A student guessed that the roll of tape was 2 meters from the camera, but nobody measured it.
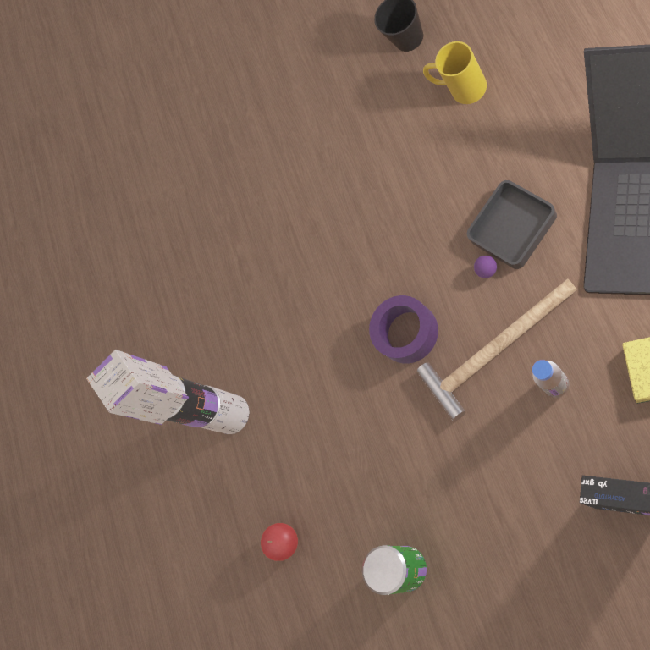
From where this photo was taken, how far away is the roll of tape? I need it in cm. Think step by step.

True size ≈ 12.2 cm
Endpoints: (374, 311), (433, 346)
Apparent size = √((433 - 374)² + (346 - 311)²) = 69 px
Focal length ≈ 860 px
Distance from the camera = focal length × true size / apparent size = 860 × 12.2 / 69 = 152.1 cm
